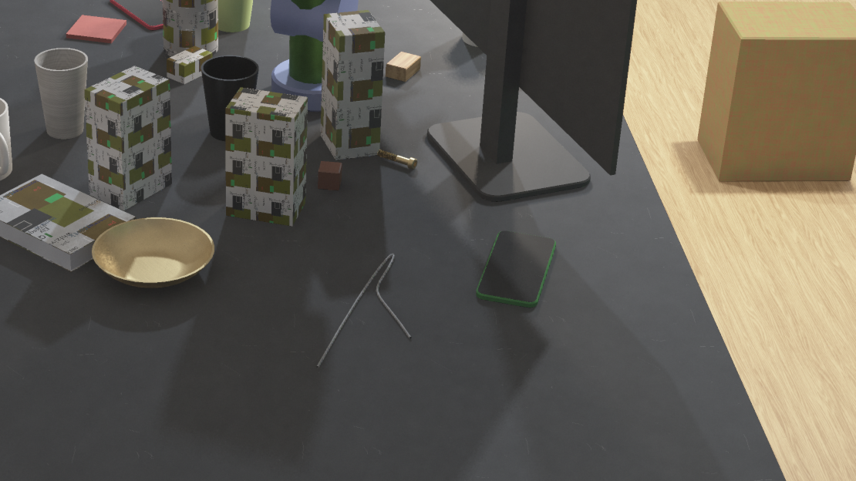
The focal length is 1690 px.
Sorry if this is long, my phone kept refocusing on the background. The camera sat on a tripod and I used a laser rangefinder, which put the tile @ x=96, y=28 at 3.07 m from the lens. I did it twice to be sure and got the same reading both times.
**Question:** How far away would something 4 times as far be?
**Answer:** 12.28 m

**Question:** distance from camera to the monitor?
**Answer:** 2.53 m

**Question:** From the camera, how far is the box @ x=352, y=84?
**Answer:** 2.63 m

